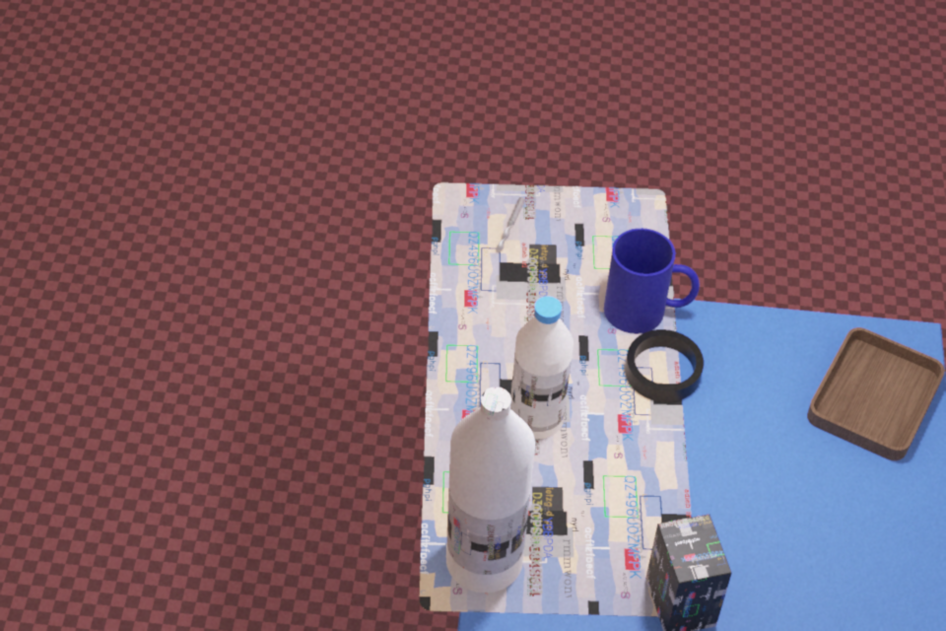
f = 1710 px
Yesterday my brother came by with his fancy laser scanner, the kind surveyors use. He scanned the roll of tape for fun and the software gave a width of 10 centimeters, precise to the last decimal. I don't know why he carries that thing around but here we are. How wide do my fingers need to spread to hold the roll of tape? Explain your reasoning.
Actual span = 10.0 cm (your figure)
There's nothing to calculate: the width is 10.0 cm.
